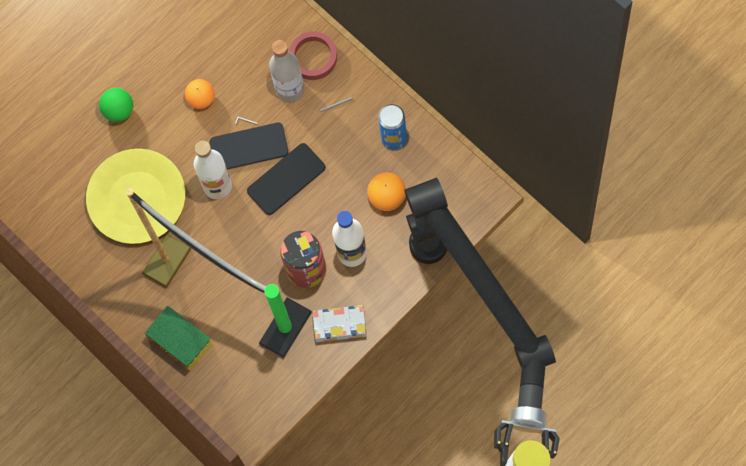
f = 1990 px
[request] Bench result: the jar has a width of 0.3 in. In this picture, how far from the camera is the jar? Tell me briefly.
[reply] Roughly 12.7 ft from the viewpoint.
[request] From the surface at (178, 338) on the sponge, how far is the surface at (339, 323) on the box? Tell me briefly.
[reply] approx 1.1 ft
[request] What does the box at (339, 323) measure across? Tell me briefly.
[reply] roughly 0.2 ft
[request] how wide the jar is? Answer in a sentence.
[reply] That 0.3 in doesn't fit this picture. I'd estimate 0.3 ft.
